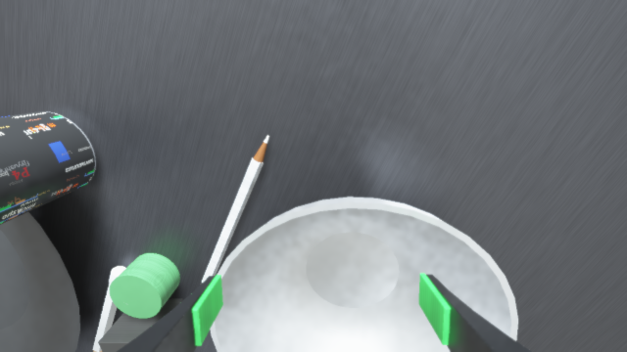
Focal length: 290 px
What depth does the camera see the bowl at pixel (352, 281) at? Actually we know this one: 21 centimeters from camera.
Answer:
You said it's 21 centimeters.
